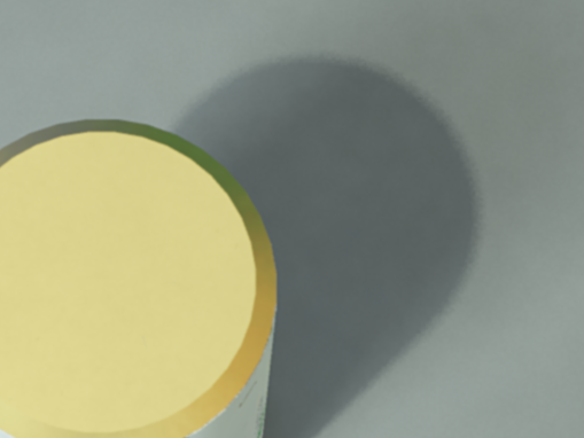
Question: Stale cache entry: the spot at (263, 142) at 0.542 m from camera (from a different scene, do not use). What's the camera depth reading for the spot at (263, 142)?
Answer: 0.717 m

